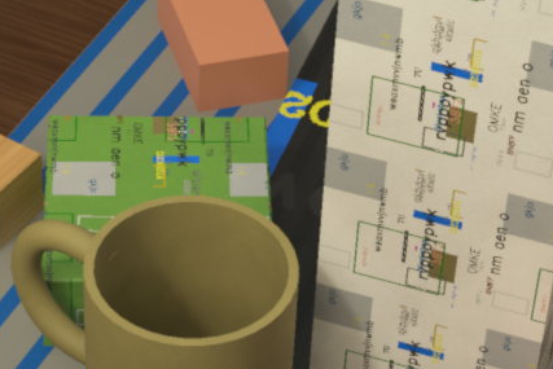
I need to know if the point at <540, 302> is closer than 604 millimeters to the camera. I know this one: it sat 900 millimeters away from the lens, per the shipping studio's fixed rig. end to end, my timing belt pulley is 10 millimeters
No.
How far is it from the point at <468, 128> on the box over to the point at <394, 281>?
92 millimeters.
